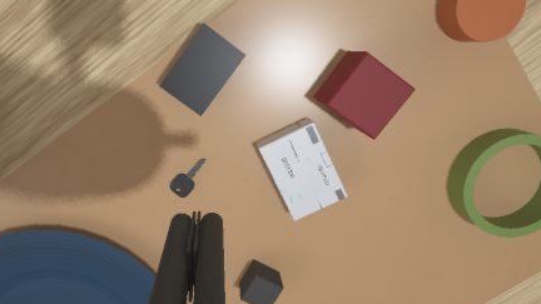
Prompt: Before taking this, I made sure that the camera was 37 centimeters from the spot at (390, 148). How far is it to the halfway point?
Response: 18.5 centimeters

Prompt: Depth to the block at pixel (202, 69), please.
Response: approximately 30.5 centimeters

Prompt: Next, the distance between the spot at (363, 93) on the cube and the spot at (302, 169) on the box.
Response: approximately 8.1 centimeters

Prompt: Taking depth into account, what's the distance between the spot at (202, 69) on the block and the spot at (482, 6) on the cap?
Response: approximately 21.7 centimeters

